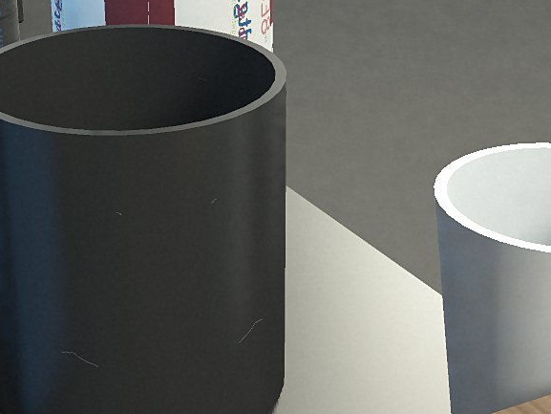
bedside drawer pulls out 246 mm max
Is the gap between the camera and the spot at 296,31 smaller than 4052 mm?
yes
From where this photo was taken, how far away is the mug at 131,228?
356 mm.
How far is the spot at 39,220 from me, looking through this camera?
Looks like 360 mm.
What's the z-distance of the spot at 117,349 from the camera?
Roughly 371 mm.
